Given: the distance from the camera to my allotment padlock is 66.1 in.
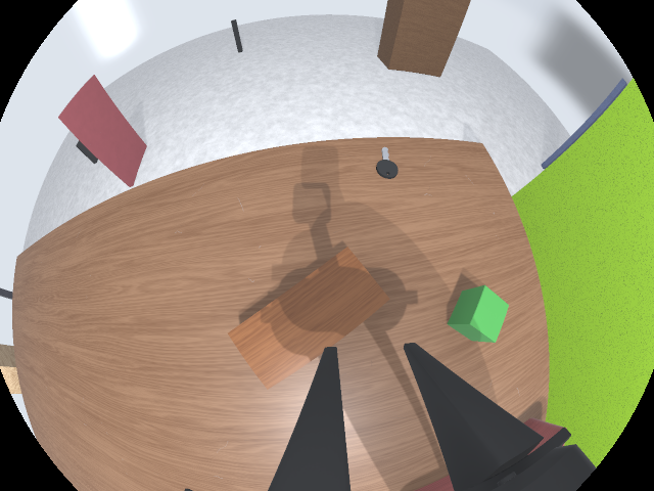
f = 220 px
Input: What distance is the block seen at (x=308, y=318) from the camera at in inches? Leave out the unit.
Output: 6
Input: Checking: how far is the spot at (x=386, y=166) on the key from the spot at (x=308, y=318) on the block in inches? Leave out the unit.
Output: 7.1
